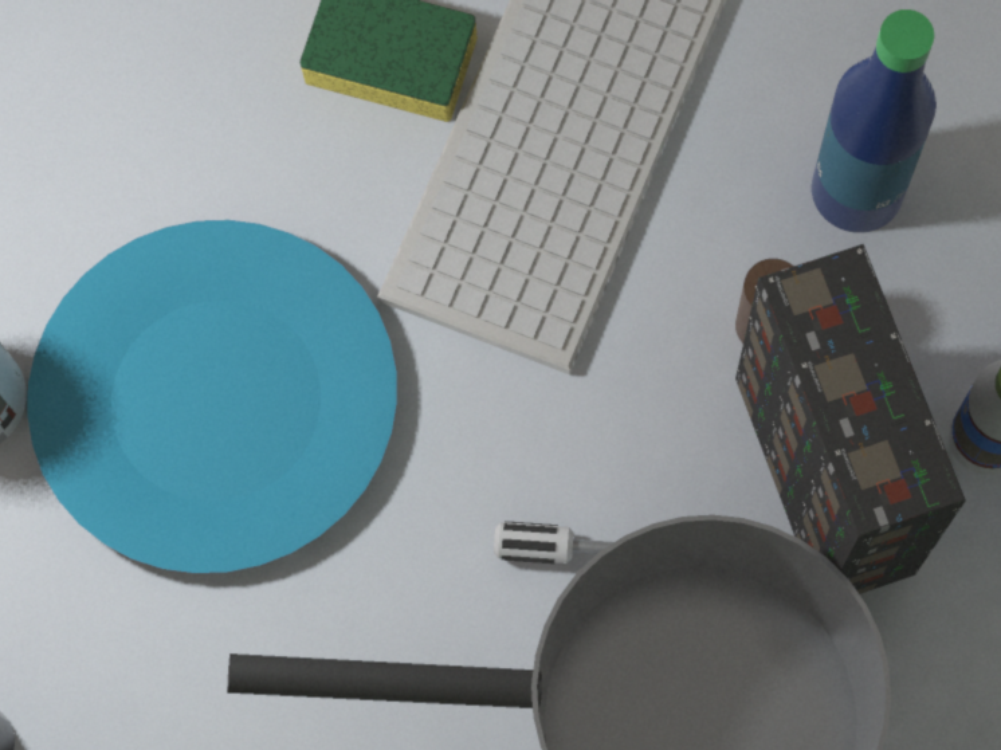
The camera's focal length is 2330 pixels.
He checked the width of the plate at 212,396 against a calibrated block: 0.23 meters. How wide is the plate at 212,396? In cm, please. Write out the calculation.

Actual span = 23.0 cm (from the question)
Answer: 23.0 cm
